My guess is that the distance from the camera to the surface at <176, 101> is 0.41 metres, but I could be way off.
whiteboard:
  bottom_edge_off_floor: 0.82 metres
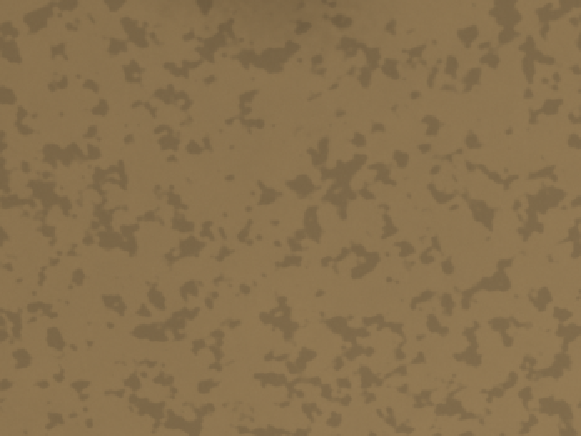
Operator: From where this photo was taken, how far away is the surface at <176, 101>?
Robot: I'd estimate 0.14 metres.
